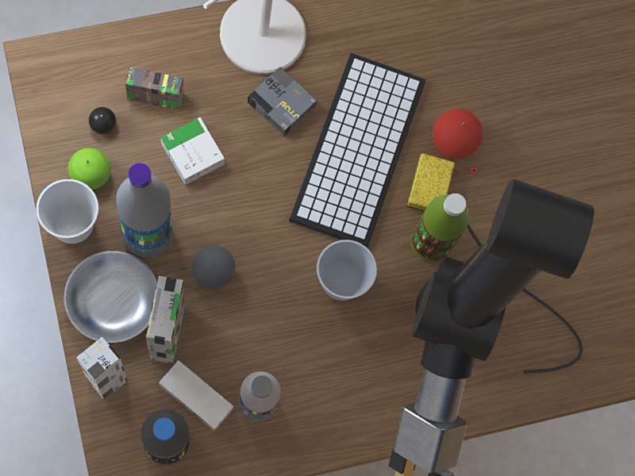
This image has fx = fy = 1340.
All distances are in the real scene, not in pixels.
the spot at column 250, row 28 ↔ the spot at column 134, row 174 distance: 0.48 m
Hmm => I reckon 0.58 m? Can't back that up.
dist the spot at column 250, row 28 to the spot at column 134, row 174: 0.48 m
